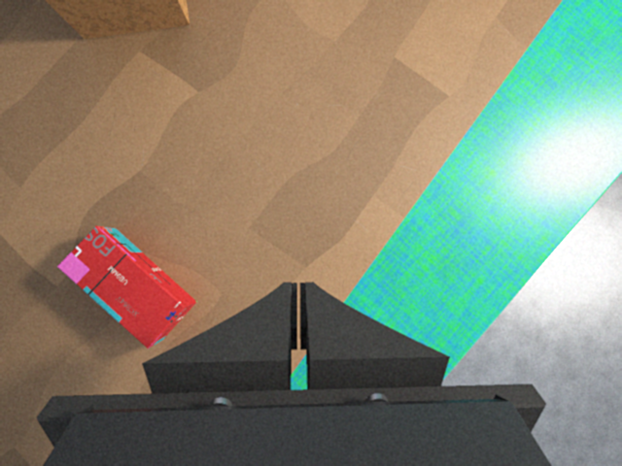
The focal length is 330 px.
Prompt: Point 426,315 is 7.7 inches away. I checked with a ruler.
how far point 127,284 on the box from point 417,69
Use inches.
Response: Around 8.3 inches

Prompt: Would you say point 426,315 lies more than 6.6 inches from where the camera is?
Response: Yes

